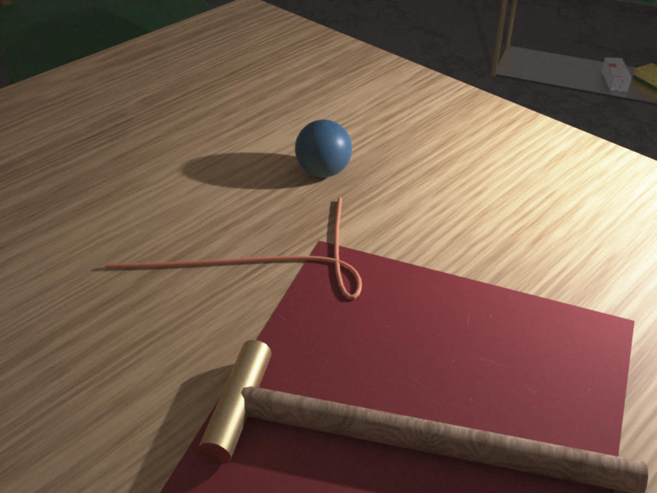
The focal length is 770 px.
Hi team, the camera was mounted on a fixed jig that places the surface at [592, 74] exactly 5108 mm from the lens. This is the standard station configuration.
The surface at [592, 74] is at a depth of 5108 mm.
